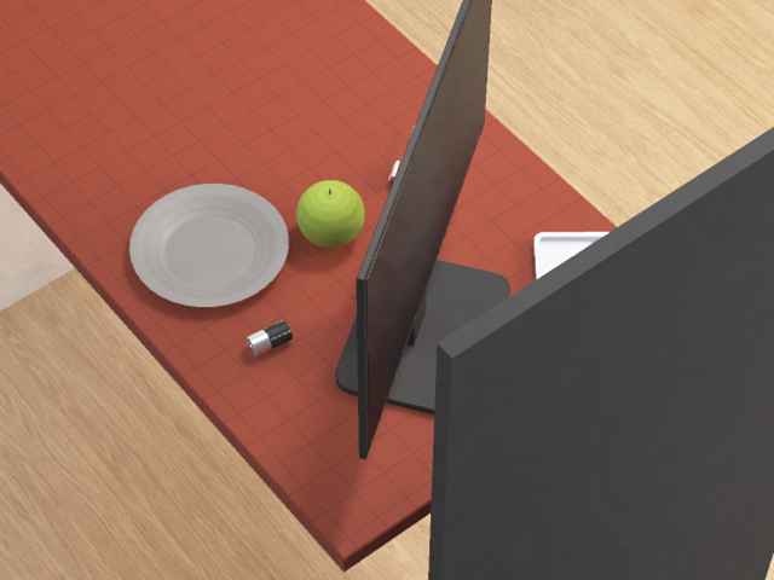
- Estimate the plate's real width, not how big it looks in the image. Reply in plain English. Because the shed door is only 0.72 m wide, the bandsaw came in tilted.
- Looks like 0.2 m.
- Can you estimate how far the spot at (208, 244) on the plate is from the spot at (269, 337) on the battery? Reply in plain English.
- About 0.18 m.
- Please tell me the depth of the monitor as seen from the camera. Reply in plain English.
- I'd estimate 2.18 m.
